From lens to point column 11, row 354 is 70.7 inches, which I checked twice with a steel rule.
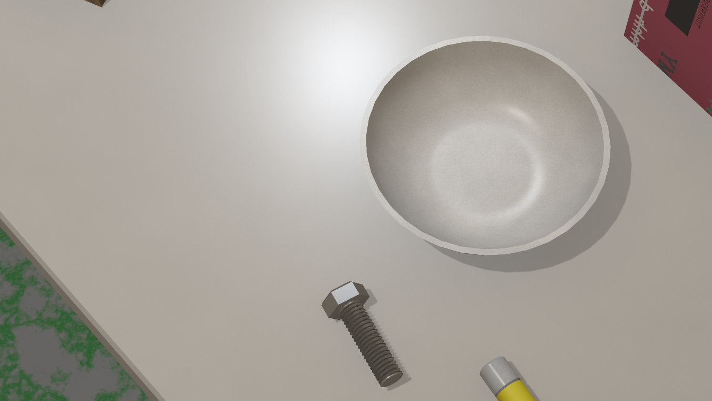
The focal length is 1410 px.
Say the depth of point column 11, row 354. 70.7 inches
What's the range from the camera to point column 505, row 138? ~33.7 inches
